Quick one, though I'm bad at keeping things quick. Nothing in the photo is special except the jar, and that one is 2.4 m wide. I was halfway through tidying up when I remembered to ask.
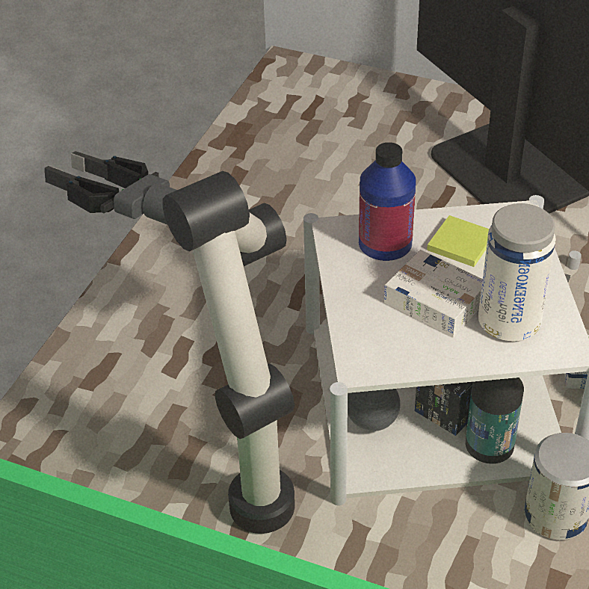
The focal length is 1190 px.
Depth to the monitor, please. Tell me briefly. The depth is 1.66 m.
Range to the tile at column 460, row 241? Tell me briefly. The depth is 1.42 m.
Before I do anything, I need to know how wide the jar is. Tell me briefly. That 2.4 m doesn't fit this picture. I'd estimate 0.07 m.
